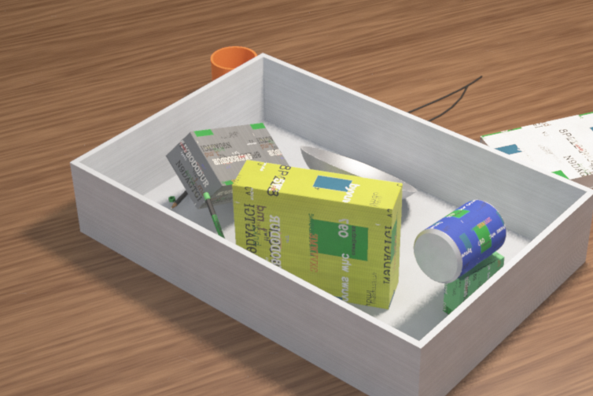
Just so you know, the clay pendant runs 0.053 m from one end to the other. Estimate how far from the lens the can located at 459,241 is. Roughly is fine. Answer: around 1.5 m
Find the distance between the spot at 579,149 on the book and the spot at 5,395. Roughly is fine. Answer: around 0.9 m
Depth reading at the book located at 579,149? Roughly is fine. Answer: around 1.9 m
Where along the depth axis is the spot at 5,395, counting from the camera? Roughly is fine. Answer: around 1.5 m
